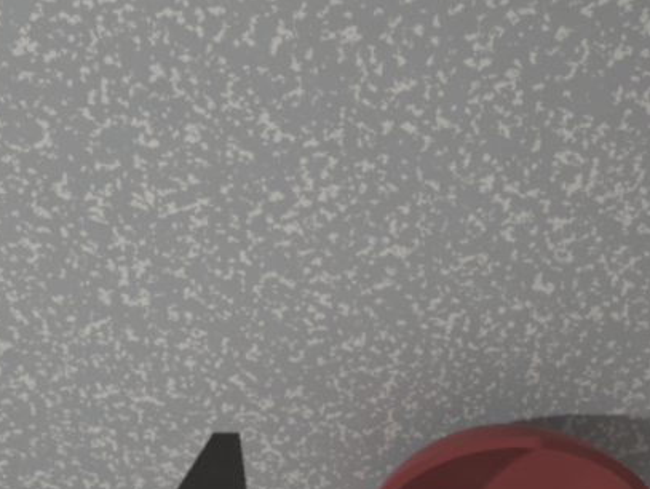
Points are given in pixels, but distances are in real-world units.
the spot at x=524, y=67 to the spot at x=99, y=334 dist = 11.8 cm
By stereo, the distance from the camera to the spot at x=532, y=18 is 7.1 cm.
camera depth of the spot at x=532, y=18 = 7.1 cm
